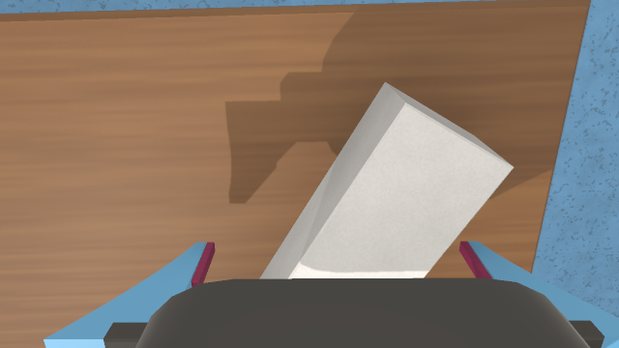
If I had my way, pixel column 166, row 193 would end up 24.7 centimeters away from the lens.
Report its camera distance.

approximately 15.3 centimeters

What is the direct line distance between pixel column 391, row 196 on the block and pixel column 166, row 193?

approximately 8.2 centimeters

